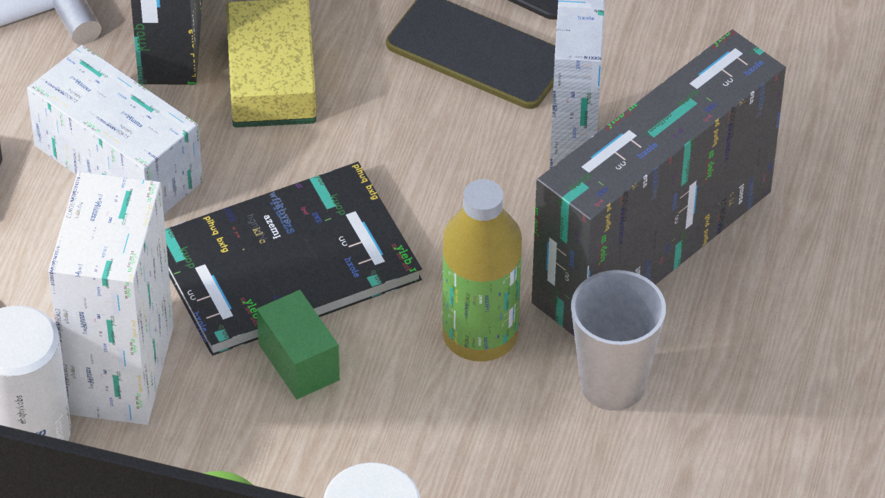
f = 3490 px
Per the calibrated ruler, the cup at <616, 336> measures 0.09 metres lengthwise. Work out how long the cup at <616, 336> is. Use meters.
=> 0.09
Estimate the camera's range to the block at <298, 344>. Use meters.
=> 2.2
